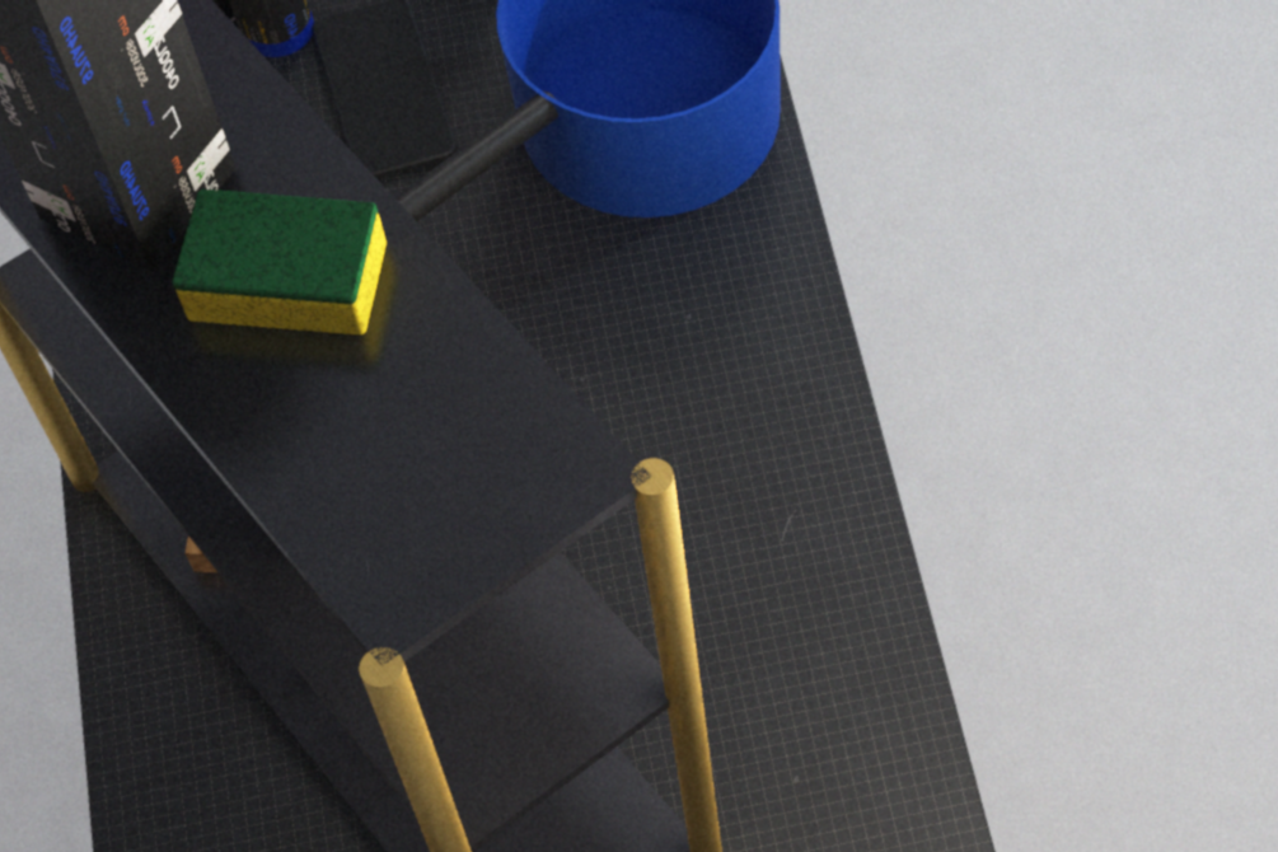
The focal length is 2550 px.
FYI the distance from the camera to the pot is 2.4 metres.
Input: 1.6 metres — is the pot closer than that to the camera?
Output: no
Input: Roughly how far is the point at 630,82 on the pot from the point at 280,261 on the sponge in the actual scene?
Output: 0.91 metres
